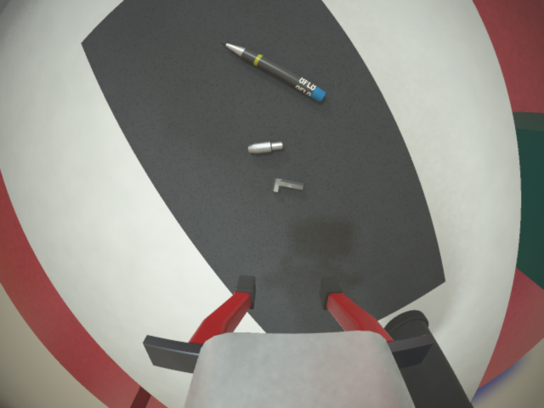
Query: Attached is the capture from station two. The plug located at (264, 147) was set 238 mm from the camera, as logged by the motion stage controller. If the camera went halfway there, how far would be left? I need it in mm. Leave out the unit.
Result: 119
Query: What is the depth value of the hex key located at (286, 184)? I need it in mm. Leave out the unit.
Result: 253
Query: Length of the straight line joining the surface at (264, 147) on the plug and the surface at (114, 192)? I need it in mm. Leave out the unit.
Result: 209
